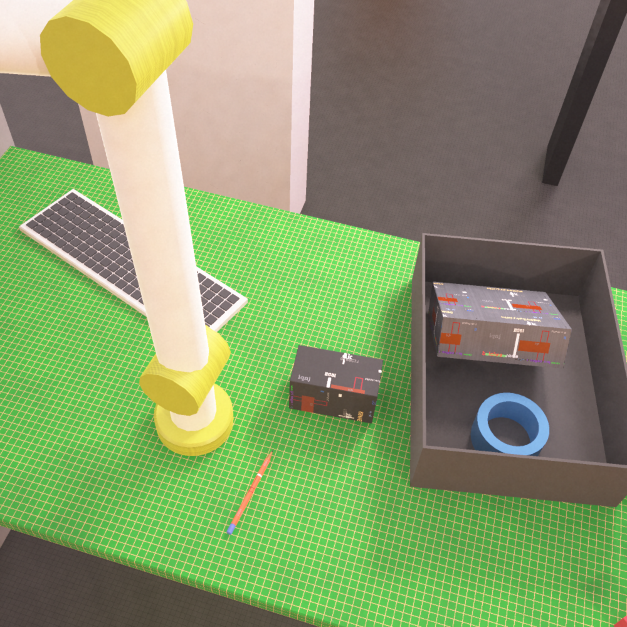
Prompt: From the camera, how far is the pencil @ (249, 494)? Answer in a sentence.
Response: I'd estimate 1060 millimetres.

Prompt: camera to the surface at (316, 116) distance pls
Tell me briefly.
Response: About 3023 millimetres from the camera.

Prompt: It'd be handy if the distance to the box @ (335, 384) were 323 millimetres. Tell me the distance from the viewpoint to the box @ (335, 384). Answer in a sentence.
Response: It's about 1094 millimetres away.

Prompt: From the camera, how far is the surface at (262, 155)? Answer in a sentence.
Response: The depth is 2334 millimetres.

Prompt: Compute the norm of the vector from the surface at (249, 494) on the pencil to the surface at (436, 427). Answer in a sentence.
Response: I'd say 304 millimetres.

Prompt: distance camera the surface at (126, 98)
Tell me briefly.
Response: Somewhere near 610 millimetres.

